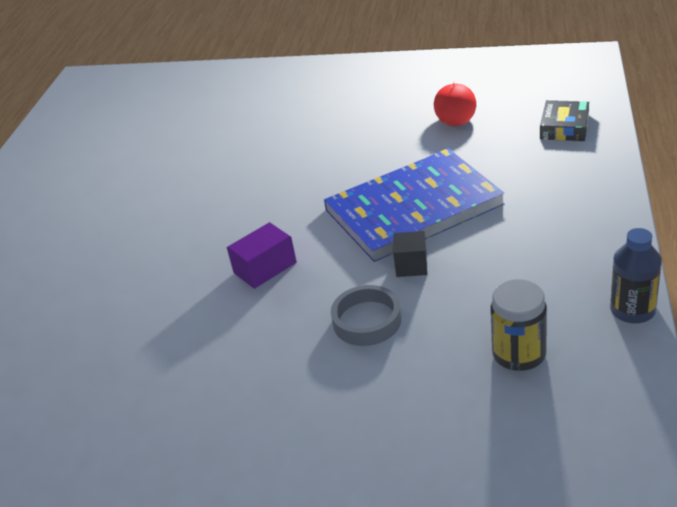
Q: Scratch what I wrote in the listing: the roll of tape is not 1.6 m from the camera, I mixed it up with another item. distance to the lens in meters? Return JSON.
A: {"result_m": 1.15}
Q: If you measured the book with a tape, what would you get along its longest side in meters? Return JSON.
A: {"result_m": 0.23}
